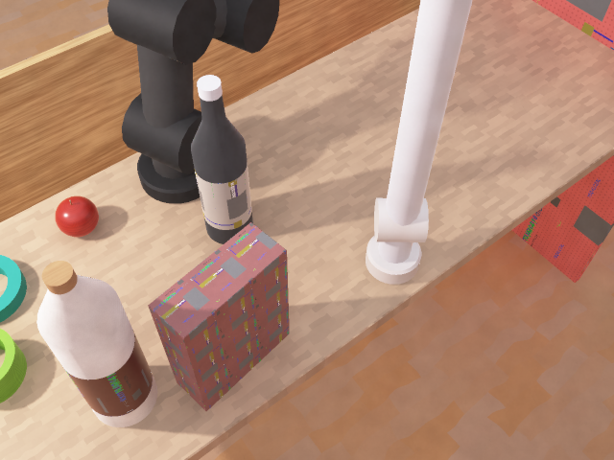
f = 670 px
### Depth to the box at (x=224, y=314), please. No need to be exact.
~76 cm

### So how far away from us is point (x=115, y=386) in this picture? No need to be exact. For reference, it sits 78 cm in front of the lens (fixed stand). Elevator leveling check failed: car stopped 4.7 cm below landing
78 cm

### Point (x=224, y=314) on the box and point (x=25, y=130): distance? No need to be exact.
~69 cm

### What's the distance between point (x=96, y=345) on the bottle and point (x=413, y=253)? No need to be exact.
~49 cm

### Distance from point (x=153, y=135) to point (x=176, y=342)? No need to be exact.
~38 cm

